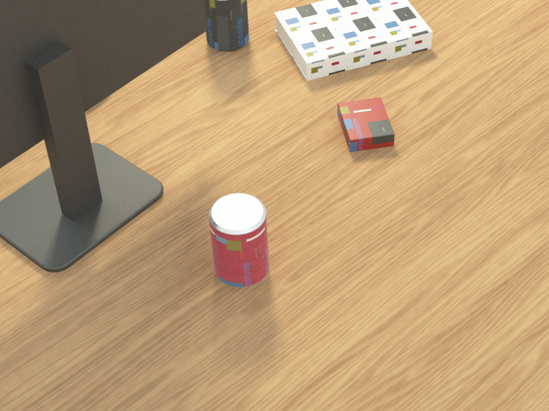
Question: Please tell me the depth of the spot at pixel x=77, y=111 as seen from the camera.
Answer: 142cm

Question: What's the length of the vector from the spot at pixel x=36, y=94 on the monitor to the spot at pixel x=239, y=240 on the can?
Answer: 32cm

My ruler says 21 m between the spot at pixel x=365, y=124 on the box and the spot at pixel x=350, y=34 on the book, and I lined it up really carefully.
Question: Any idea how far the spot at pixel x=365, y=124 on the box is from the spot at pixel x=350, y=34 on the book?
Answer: That 21 m doesn't fit this picture. I'd estimate 21cm.

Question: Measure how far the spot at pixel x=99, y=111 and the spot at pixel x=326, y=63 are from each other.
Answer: 37cm

